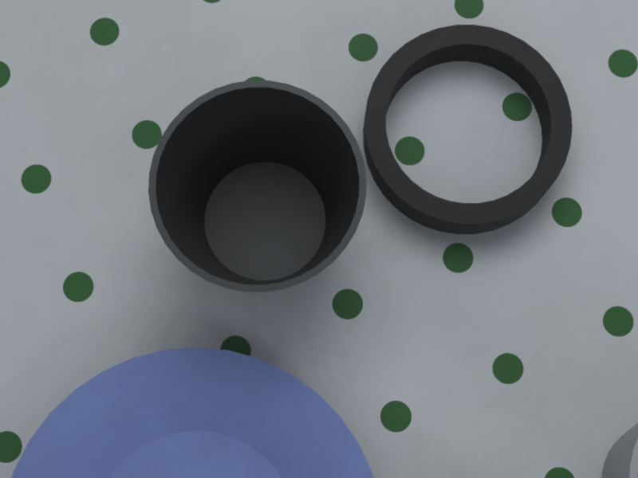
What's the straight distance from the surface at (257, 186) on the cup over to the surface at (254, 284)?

9.3 centimetres

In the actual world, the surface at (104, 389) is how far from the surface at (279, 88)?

15.7 centimetres

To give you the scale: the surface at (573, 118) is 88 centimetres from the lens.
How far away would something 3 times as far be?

264 centimetres

